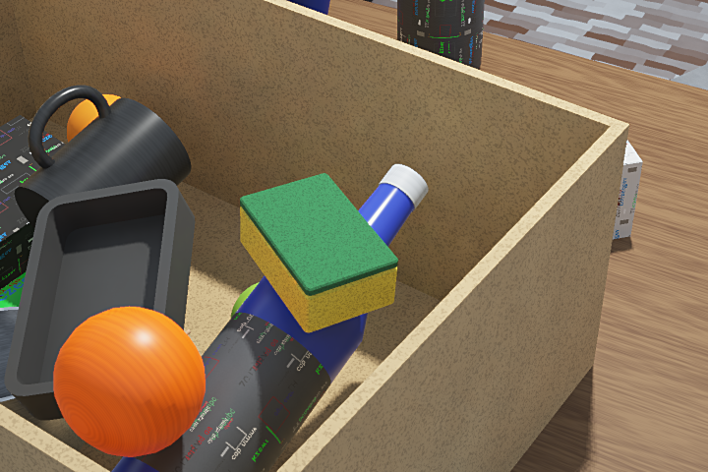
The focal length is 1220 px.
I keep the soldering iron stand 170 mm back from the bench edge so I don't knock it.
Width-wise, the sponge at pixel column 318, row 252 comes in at 69 mm.
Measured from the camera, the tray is 812 mm away.
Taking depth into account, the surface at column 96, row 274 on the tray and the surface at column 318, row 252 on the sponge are 181 mm apart.
